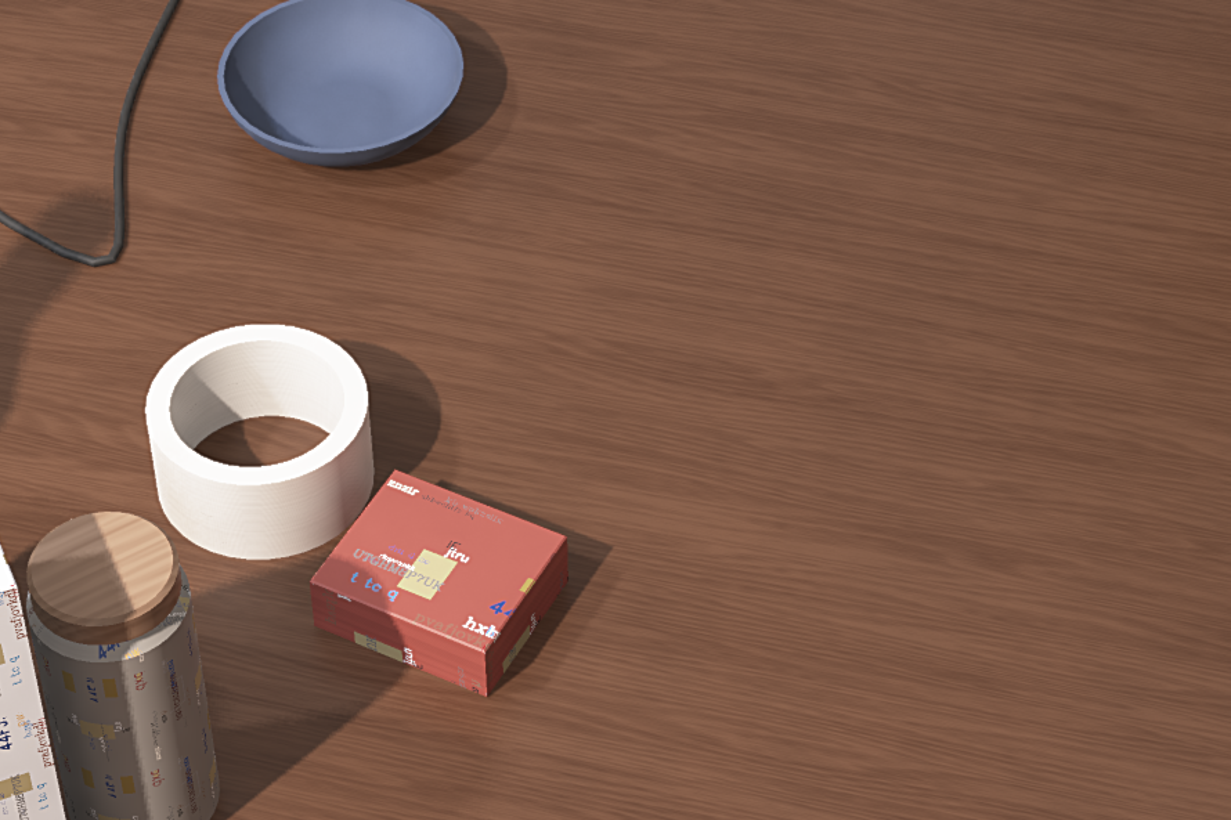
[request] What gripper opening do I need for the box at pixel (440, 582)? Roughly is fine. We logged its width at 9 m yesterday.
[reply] That 9 m doesn't fit this picture. I'd estimate 9 cm.
